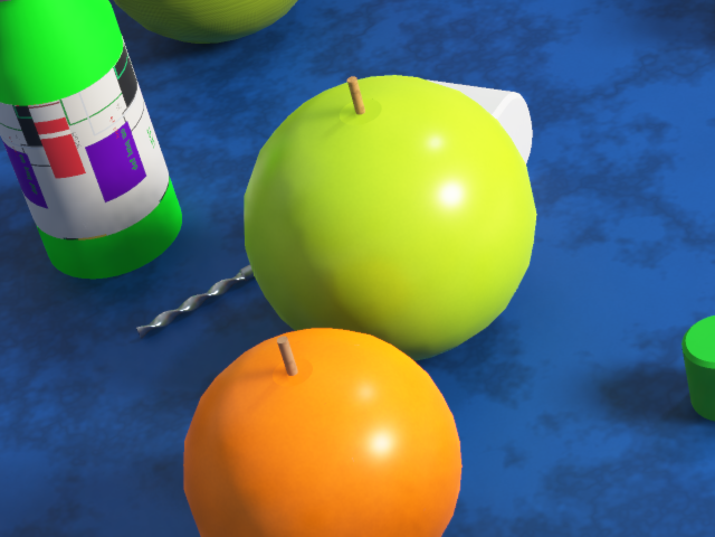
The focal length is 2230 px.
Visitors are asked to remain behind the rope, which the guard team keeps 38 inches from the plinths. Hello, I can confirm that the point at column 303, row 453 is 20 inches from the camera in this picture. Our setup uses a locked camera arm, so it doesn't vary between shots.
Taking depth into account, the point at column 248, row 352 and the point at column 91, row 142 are 5 inches apart.
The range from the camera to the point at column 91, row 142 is 25 inches.
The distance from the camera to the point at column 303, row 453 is 20 inches.
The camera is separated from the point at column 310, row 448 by 20 inches.
